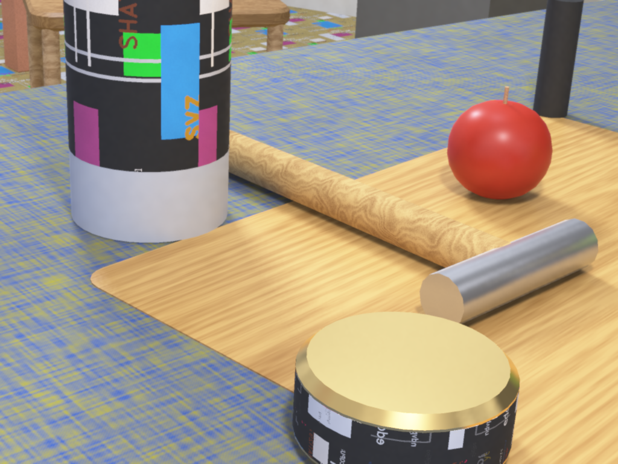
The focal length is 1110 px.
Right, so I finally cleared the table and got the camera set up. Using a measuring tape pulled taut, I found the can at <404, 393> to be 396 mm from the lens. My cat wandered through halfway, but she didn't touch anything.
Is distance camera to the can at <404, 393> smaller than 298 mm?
Nope.
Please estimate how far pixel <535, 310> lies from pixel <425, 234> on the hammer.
70 mm.
